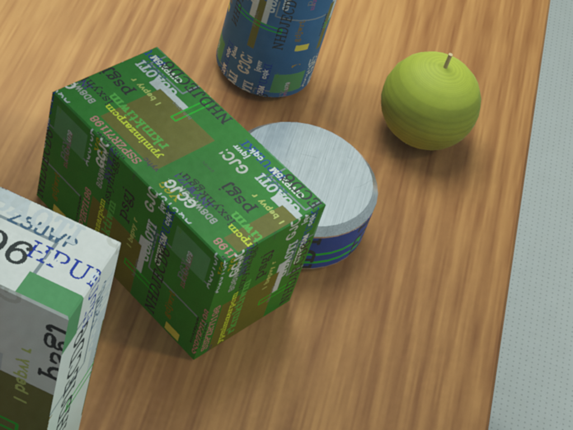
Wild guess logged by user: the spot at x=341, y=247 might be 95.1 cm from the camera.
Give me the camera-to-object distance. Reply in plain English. 75.3 cm from the camera.
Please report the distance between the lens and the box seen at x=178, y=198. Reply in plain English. It's 66.7 cm away.
